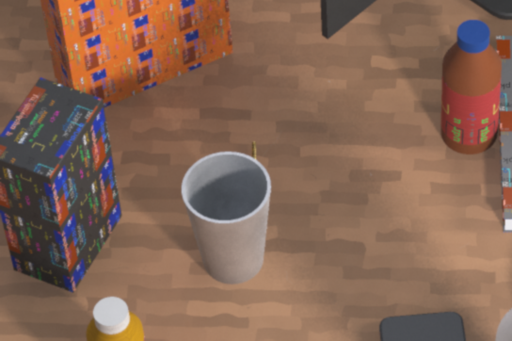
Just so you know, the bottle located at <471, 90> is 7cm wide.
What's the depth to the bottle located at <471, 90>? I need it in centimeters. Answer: approximately 259cm
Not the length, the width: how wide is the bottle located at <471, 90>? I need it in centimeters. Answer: 7cm
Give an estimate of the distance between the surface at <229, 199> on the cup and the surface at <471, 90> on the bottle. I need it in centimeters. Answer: approximately 32cm
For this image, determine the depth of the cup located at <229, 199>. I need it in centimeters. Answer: approximately 257cm
